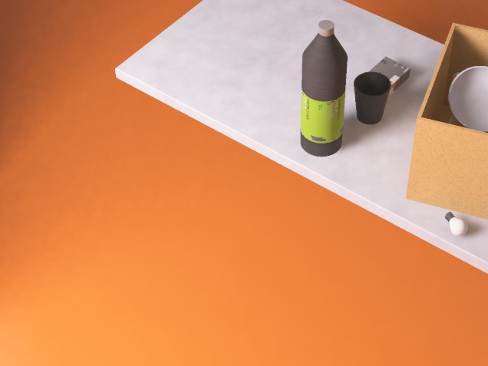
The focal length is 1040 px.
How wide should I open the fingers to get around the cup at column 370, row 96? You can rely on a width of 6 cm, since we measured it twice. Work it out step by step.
Real size = 6.0 cm (from the question)
No estimate is needed, so the answer is 6.0 cm.
